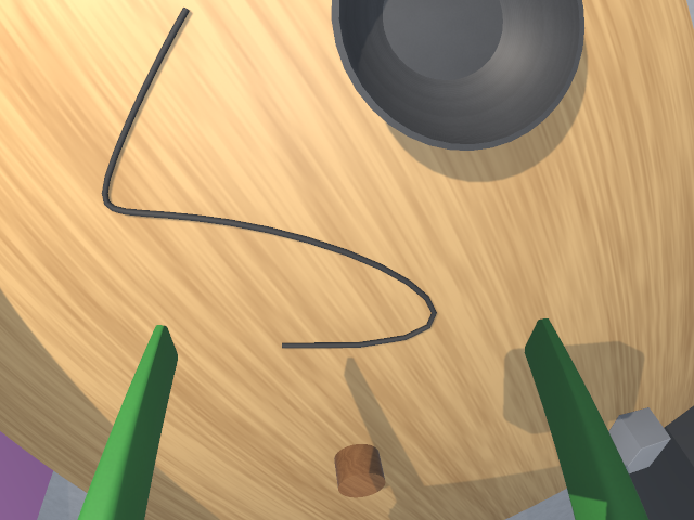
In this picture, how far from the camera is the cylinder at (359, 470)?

It's roughly 315 mm from the lens.

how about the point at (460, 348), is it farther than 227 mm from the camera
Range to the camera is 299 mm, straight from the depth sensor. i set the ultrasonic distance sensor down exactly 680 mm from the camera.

Yes

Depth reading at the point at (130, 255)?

That's 230 mm.

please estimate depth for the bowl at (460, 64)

The depth is 200 mm.

